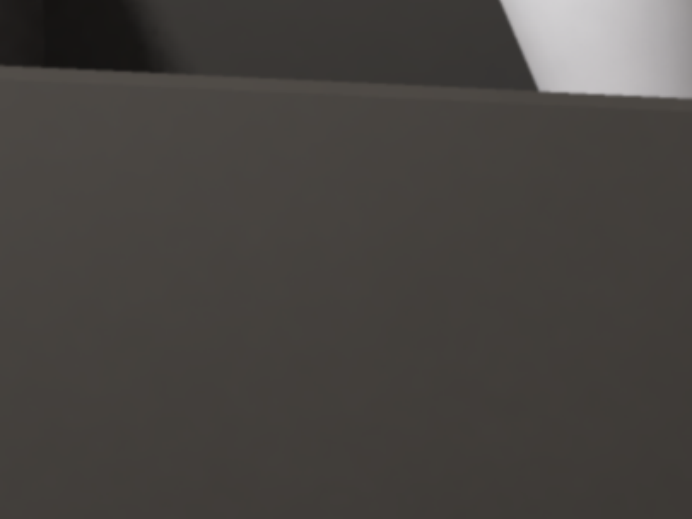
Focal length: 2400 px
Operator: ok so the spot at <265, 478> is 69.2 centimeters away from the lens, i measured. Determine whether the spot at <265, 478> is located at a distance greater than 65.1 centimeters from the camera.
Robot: Yes
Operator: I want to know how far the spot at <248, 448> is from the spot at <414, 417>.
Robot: 4.9 centimeters
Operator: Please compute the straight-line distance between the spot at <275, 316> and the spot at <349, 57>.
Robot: Straight line: 34.5 centimeters.
